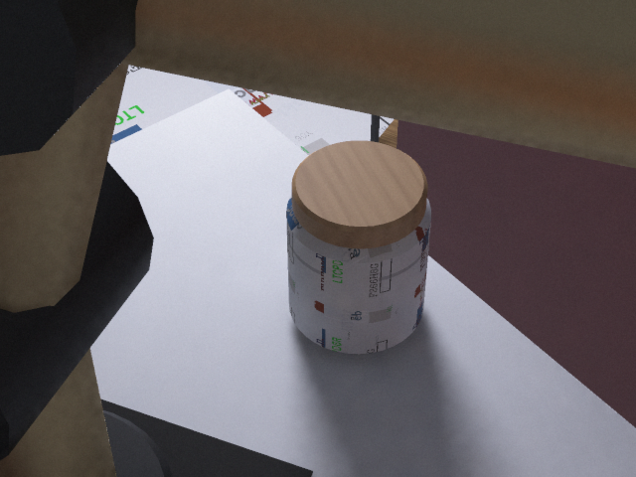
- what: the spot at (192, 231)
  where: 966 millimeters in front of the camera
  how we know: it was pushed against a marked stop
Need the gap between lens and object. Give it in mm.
966 millimeters

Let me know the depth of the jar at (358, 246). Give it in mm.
797 millimeters

